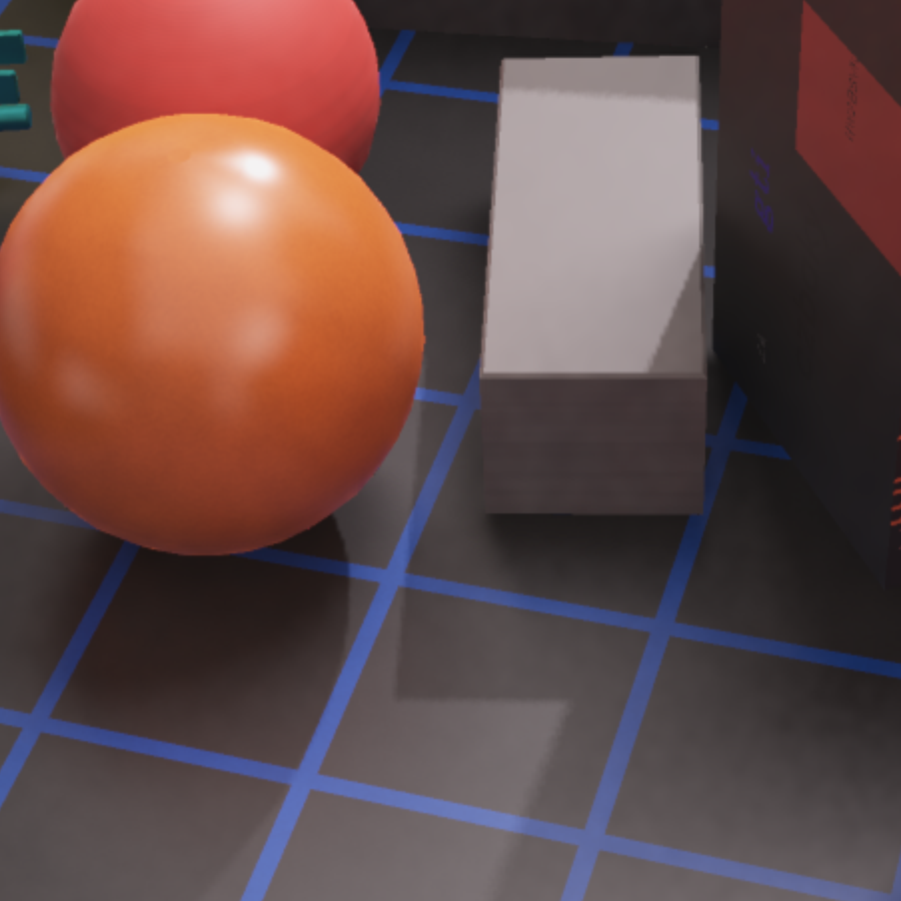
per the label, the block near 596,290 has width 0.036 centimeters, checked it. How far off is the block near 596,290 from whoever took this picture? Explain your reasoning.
0.036 centimeters can't be right, so I'll go by the picture.
True size ≈ 3.3 cm
Edge pixels: (486, 285), (704, 285)
Apparent size = 704 − 486 = 218 px
Focal length ≈ 2690 px
Depth = focal length × true size / apparent size = 2690 × 3.3 / 218 = 40.7 cm
